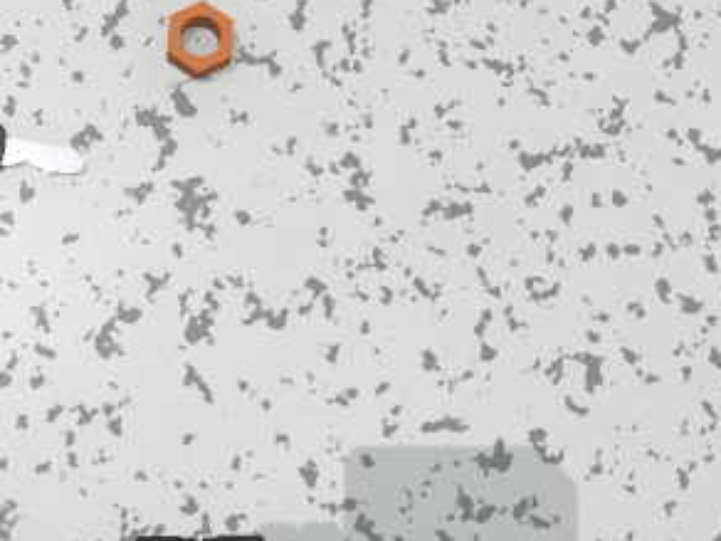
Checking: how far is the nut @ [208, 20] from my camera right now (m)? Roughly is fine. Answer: 0.29 metres
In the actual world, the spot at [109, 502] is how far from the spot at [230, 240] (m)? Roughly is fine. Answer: 0.08 metres
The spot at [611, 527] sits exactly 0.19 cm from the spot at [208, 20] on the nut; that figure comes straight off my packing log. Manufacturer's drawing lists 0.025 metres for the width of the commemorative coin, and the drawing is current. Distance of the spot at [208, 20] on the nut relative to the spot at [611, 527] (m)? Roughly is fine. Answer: 0.19 cm can't be right. It looks like about 0.19 metres.
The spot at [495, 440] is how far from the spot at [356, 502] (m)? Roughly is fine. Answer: 0.04 metres
